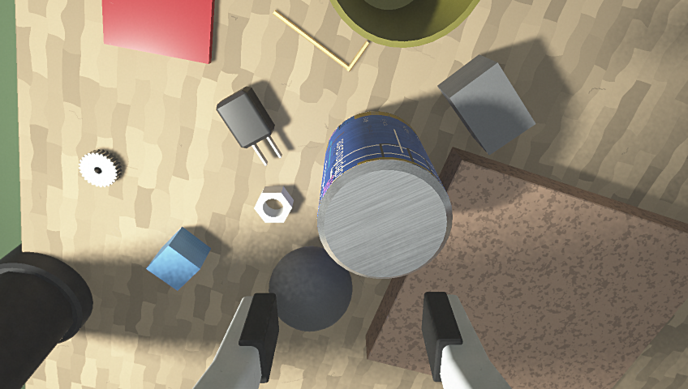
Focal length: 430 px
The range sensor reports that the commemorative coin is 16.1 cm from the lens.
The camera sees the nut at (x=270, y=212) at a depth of 34.2 cm.
